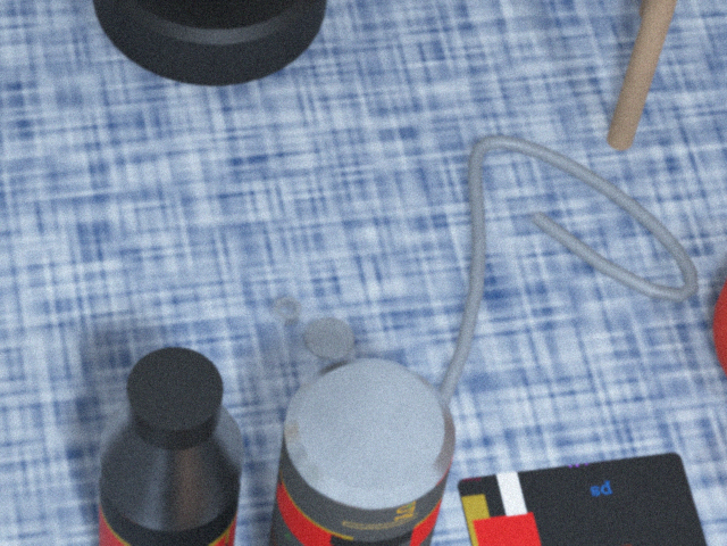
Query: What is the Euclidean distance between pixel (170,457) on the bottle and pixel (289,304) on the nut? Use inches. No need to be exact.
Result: Estimated: 7 inches.
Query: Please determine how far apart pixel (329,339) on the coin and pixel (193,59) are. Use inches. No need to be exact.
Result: The distance is about 5 inches.
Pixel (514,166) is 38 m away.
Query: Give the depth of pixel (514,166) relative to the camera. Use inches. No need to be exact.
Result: 38 m can't be right. It looks like about 38 inches.
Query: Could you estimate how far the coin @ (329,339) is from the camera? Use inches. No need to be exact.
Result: I'd say 35 inches.
